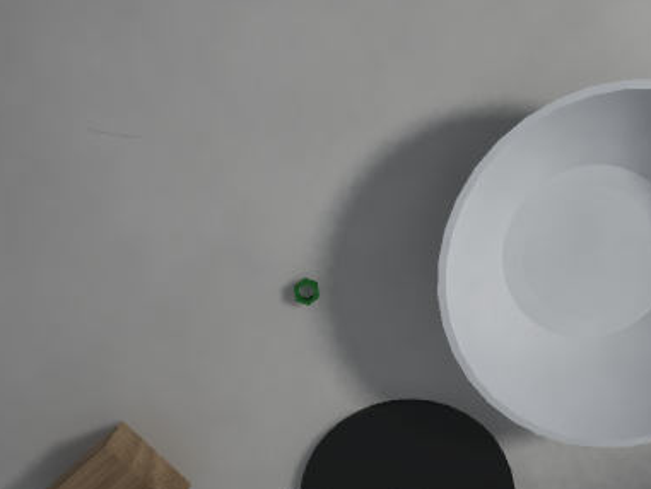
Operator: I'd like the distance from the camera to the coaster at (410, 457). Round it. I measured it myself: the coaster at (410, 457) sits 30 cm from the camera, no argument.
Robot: 30 cm.
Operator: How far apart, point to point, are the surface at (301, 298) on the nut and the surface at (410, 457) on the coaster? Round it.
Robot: 9 cm.
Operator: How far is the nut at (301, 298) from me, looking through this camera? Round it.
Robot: 29 cm.
